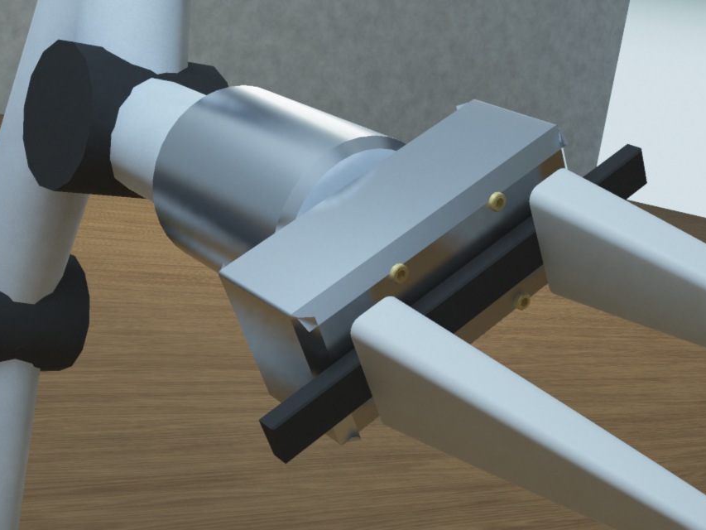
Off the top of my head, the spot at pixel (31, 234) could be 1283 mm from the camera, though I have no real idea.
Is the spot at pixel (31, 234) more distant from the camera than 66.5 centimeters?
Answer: nope
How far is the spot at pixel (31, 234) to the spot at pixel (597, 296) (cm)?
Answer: 26.3
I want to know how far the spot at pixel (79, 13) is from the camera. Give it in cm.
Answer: 43.4
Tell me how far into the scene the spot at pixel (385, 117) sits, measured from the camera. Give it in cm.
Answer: 518.1
